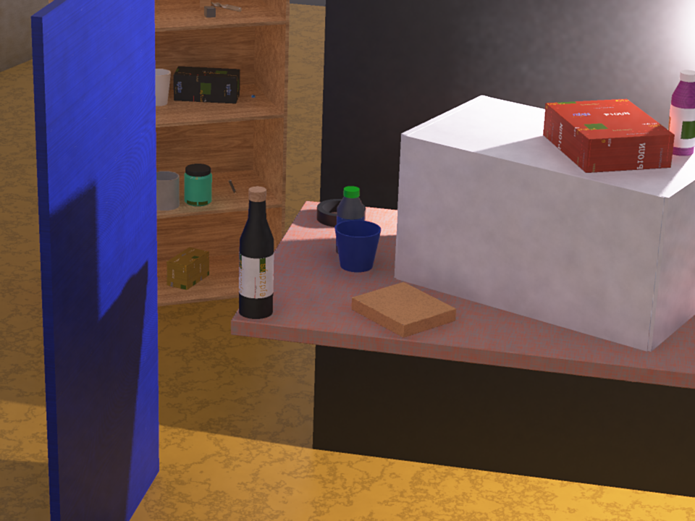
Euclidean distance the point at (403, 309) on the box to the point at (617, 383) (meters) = 0.94
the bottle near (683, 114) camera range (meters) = 3
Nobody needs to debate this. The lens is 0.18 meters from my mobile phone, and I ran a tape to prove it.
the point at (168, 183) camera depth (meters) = 4.6
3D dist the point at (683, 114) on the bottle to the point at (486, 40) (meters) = 0.66
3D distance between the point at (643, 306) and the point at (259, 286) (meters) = 0.66
